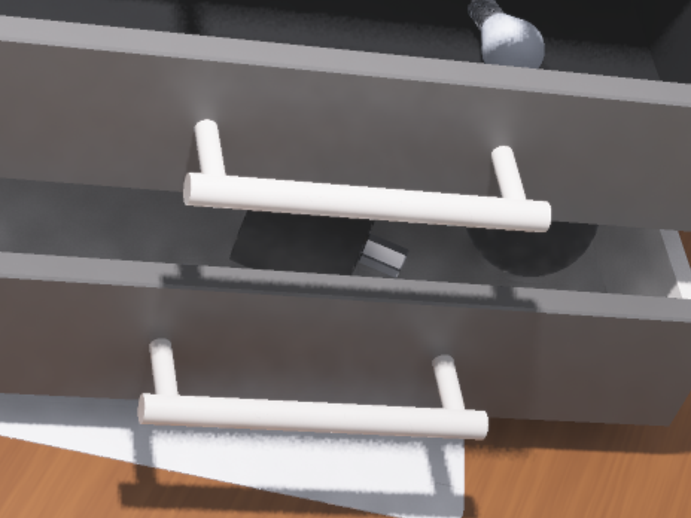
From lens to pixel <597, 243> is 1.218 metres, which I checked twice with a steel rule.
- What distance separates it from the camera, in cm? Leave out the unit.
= 121.8
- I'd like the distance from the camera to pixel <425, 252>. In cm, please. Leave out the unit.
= 118.4
